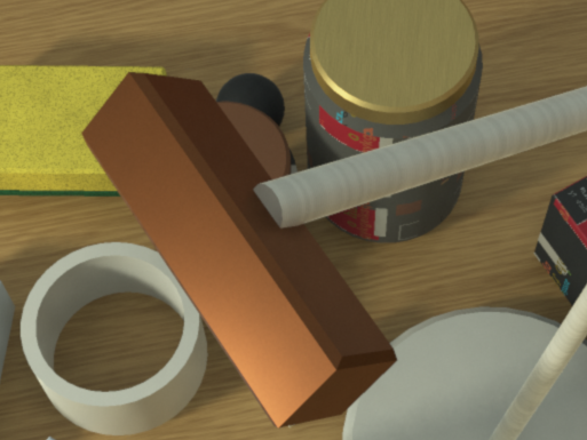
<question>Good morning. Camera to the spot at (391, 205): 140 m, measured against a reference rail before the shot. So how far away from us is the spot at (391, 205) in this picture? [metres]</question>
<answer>About 0.723 m, going by the photo. Is 140 m a typo?</answer>
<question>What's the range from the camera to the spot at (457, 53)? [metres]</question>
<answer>Somewhere near 0.658 m.</answer>
